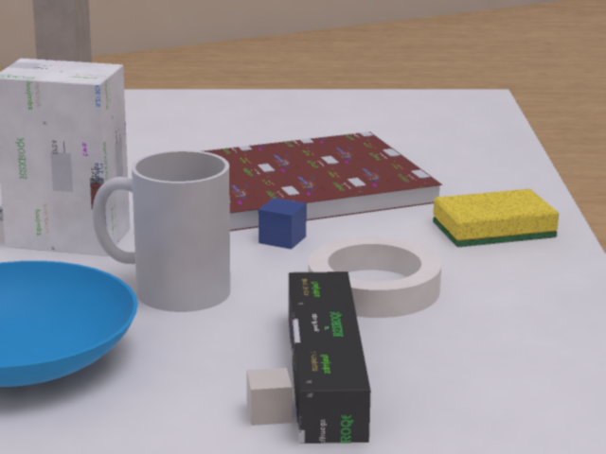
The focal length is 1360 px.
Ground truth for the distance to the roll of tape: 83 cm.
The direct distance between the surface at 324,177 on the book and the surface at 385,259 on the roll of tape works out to 13 cm.
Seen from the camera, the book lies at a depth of 95 cm.
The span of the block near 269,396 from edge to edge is 2 cm.
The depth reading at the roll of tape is 83 cm.
